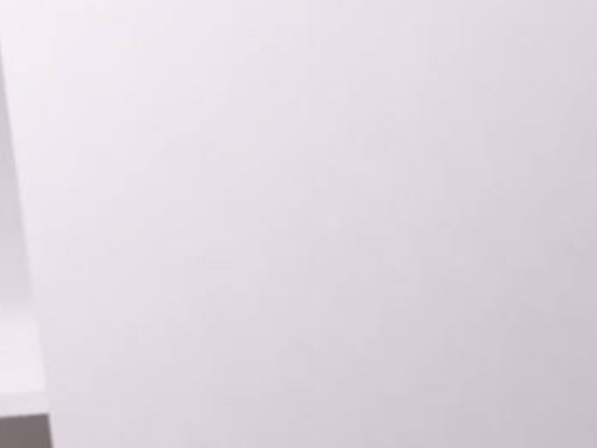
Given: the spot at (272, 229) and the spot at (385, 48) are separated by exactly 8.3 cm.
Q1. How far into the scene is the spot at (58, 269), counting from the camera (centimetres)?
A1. 150.9

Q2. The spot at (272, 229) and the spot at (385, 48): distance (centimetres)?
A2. 8.3

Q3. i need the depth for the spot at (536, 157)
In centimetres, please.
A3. 149

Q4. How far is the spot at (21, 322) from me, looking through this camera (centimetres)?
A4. 159.8

